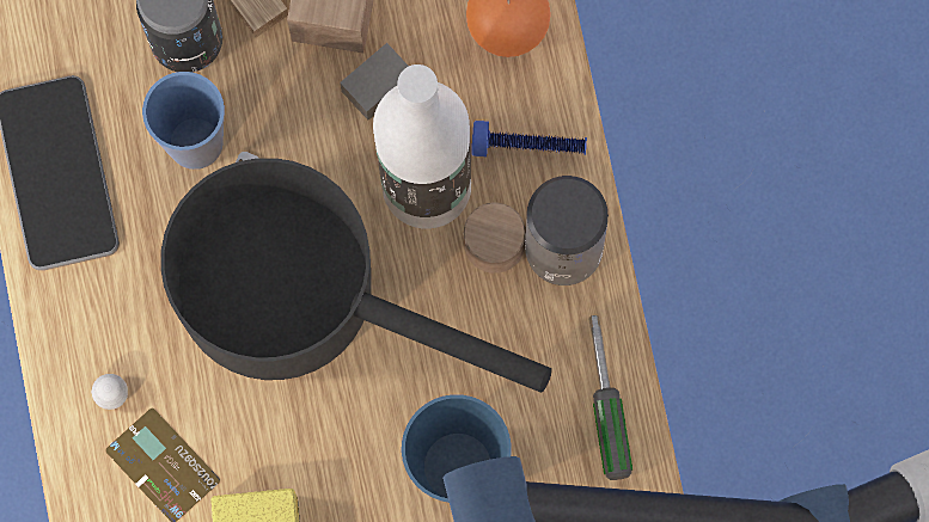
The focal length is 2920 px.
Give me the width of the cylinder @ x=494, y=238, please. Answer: Maybe 5 cm.
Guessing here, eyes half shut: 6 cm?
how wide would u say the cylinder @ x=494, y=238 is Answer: I'd estimate 5 cm.
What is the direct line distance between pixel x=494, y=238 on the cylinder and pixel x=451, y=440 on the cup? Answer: About 17 cm.
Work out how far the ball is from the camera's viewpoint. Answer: 241 cm from the camera.
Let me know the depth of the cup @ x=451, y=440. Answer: The depth is 244 cm.
